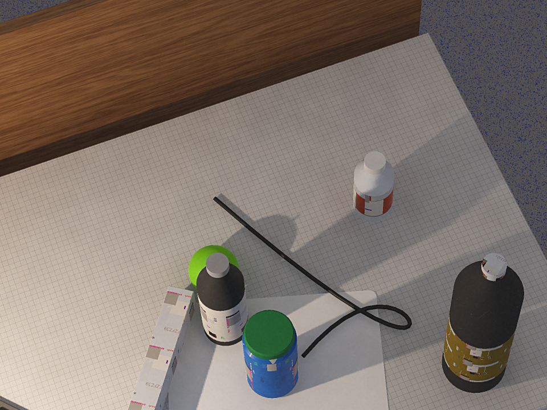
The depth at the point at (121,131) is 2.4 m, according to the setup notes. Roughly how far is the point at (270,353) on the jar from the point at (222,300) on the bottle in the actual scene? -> Roughly 0.1 m.
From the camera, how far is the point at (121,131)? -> 2.4 m.
